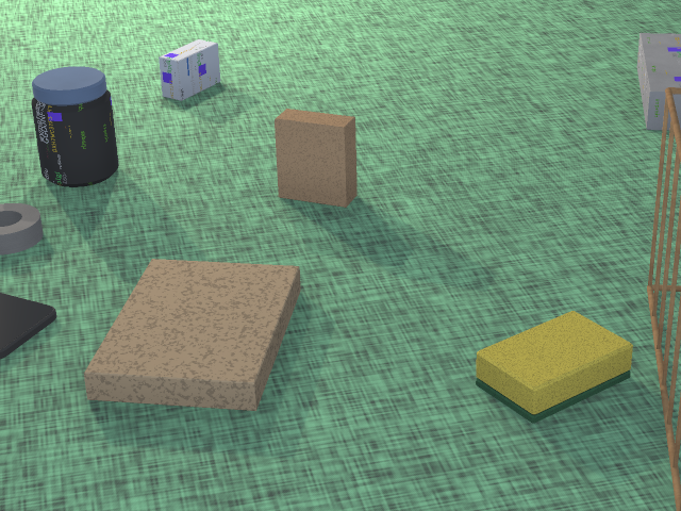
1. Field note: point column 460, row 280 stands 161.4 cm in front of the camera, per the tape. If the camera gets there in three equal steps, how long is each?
53.8 cm
